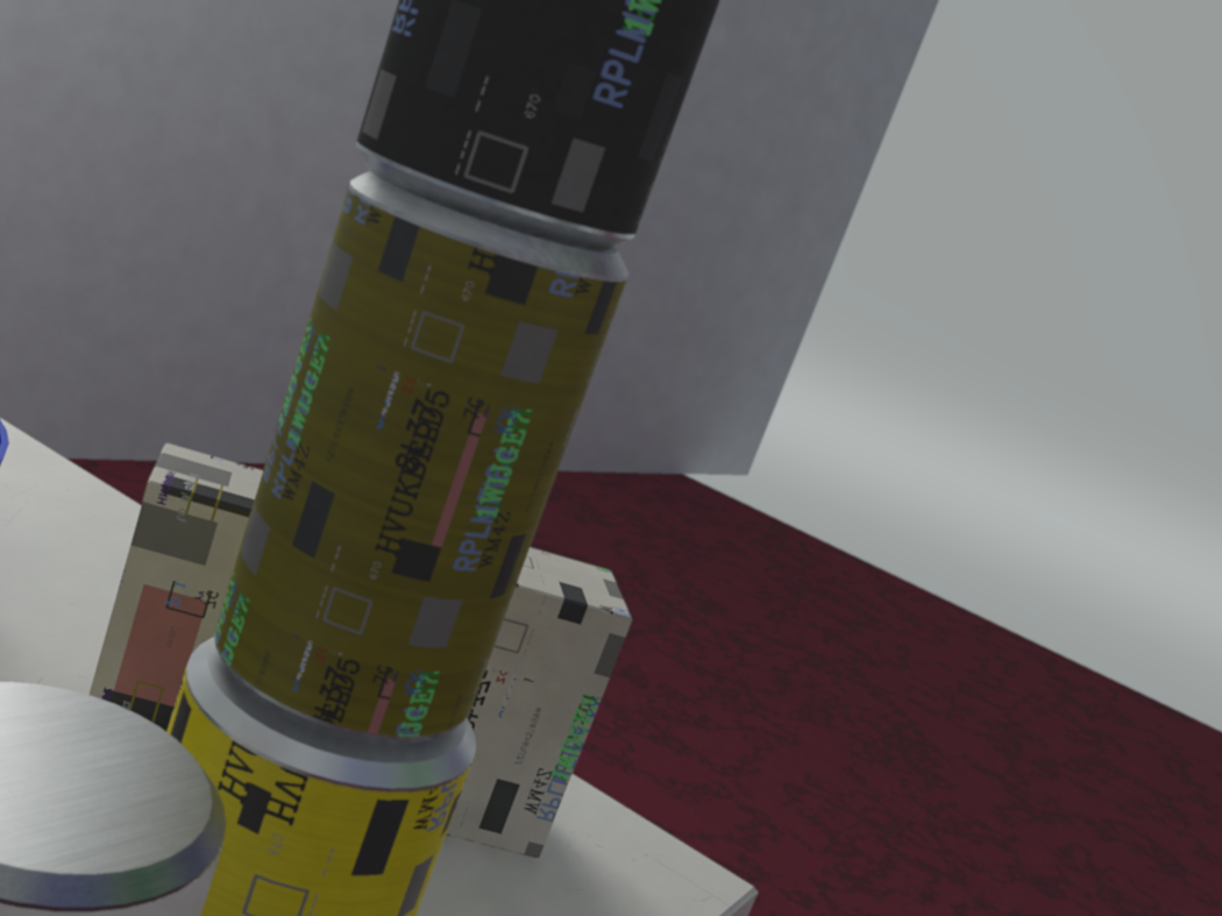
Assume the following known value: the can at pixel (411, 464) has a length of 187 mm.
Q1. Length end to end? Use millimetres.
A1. 187 mm.

